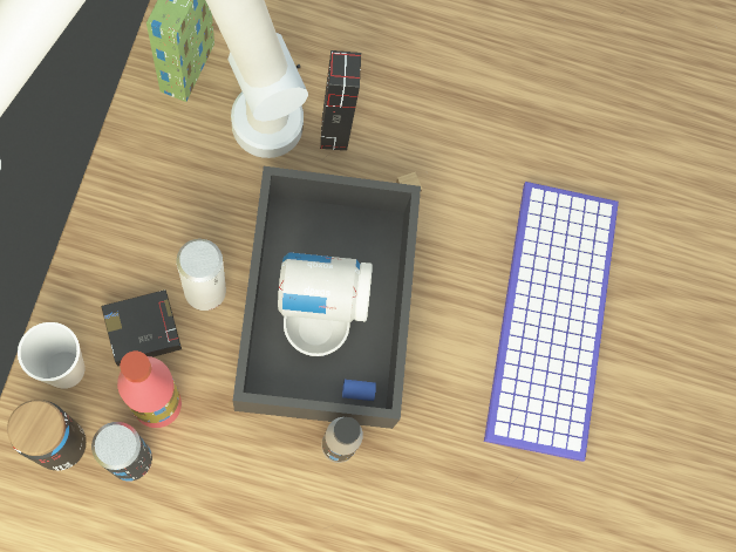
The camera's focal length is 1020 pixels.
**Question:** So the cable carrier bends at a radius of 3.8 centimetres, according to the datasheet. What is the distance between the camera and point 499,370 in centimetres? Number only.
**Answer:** 129.9

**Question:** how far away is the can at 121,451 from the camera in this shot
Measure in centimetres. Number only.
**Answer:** 110.4

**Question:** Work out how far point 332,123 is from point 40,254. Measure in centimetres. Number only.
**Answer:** 86.1

